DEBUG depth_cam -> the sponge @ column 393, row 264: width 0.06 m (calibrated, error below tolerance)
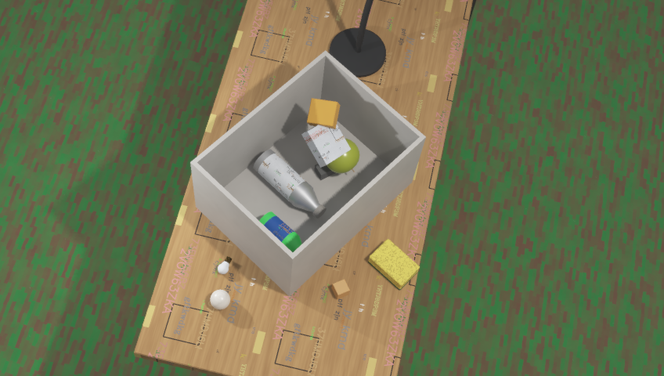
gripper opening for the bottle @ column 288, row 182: 0.05 m
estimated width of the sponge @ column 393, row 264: 0.06 m
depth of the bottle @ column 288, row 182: 1.98 m
